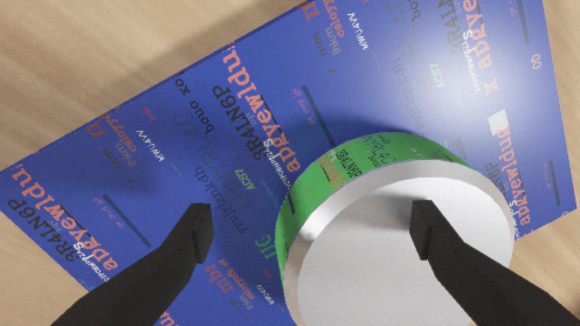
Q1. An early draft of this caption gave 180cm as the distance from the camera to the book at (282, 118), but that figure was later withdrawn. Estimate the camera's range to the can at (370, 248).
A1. around 12.3cm

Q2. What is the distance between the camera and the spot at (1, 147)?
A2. around 14.3cm

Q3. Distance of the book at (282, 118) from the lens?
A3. around 13.9cm

